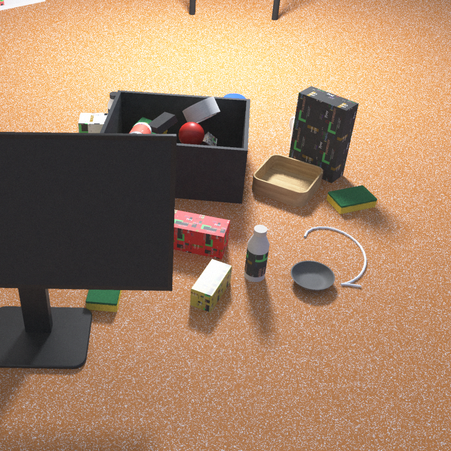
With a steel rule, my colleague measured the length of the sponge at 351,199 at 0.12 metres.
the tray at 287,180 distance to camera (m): 1.83
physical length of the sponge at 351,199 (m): 0.12
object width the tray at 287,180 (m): 0.18
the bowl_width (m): 0.1
